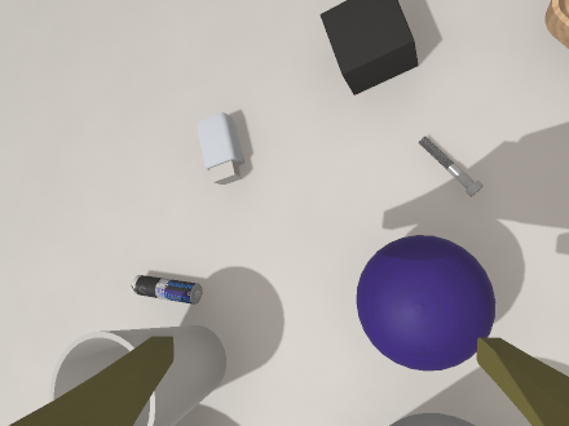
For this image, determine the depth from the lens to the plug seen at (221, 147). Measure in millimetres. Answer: 277
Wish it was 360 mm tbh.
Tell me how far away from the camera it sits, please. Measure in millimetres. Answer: 277
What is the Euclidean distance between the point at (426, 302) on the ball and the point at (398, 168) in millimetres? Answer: 100
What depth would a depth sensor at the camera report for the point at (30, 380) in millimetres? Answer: 344
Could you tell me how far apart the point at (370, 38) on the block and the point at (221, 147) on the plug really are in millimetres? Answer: 115
